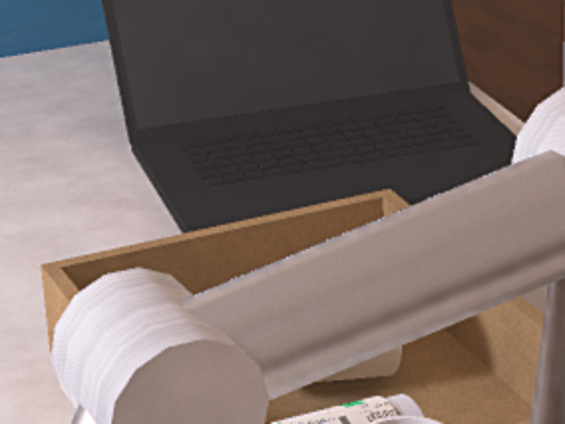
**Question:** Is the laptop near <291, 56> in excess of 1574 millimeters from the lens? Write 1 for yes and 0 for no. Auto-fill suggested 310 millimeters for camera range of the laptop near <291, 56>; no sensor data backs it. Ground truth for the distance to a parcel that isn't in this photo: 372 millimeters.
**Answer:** 1.

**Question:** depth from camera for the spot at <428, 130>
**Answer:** 2062 millimeters.

